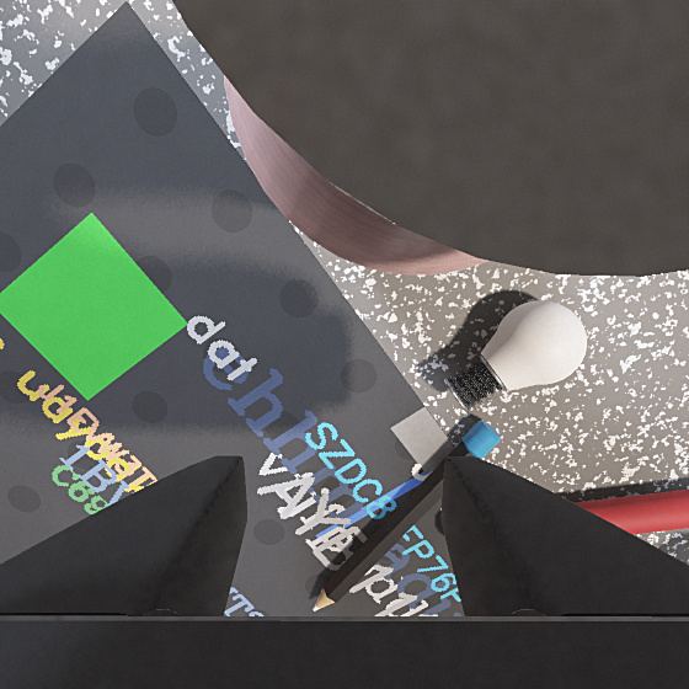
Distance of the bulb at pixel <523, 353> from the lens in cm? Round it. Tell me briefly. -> Approximately 12 cm.
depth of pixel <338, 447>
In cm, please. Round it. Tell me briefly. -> About 16 cm.
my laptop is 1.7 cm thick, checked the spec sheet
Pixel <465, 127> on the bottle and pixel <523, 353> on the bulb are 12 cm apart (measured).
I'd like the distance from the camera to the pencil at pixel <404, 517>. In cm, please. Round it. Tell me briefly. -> 16 cm.
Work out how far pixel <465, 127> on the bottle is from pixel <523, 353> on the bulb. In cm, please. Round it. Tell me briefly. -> Using the given value, 12 cm.
